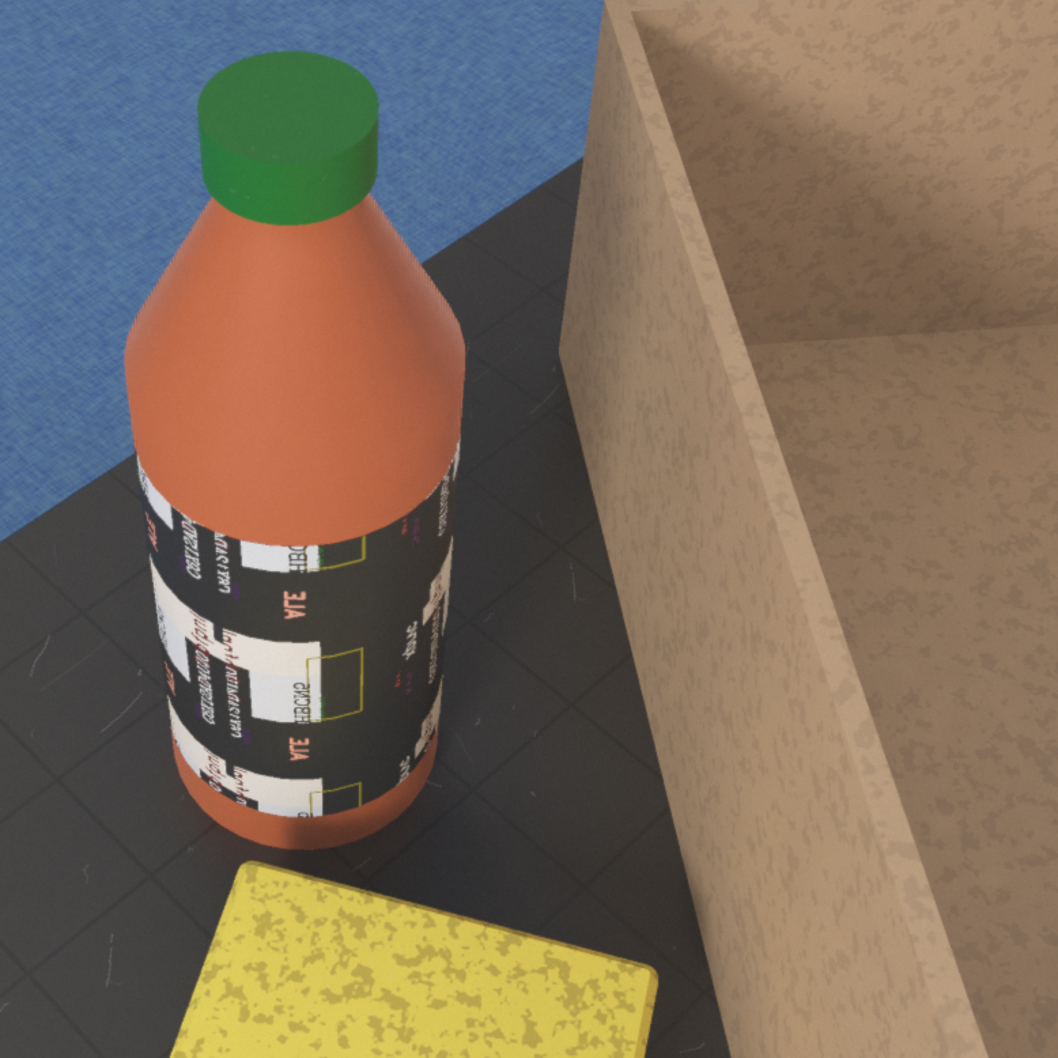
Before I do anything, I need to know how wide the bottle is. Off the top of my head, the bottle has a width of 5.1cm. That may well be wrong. about 6.1cm
